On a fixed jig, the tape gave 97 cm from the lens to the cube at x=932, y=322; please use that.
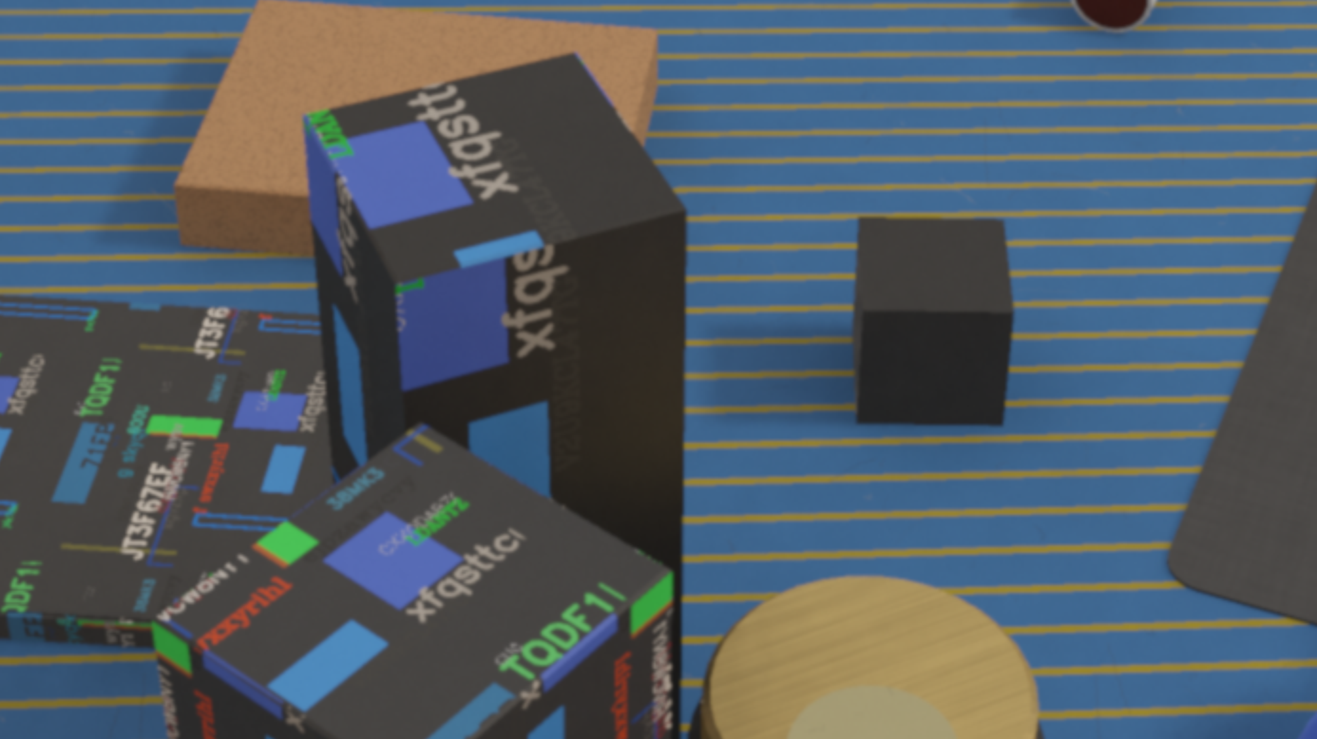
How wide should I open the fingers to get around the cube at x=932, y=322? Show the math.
Distance from the camera ≈ 97.0 cm (from the question)
Opposite edges: (854, 321), (1011, 321)
Apparent size = 1011 − 854 = 157 px
Focal length ≈ 2820 px
True size = distance from the camera × apparent size / focal length = 97.0 × 157 / 2820 = 5.4 cm
